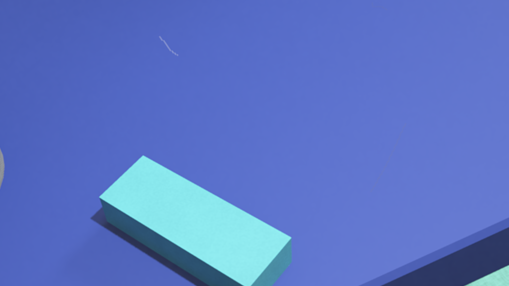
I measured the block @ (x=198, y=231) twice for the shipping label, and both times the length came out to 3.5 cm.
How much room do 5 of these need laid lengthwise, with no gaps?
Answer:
17.5 cm.
